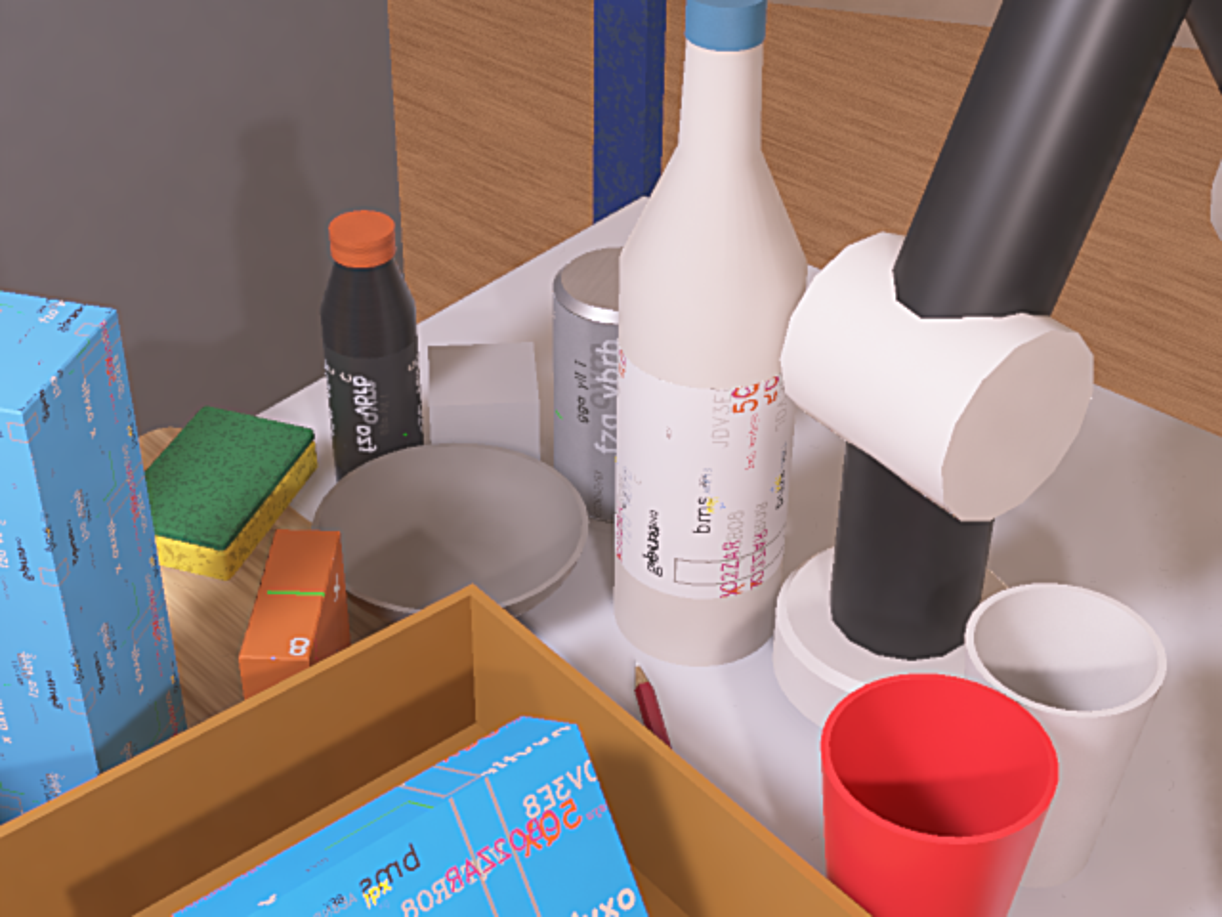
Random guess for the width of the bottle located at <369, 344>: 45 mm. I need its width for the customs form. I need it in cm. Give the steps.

Distance ~ 89.0 cm
Endpoints: (323, 348), (416, 340)
Span in the image = sqrt((416 - 323)**2 + (348 - 340)**2) = 93 px
Focal length ~ 1880 px
Physical span = distance * span in the image / focal length = 89.0 * 93 / 1880 = 4.4 cm
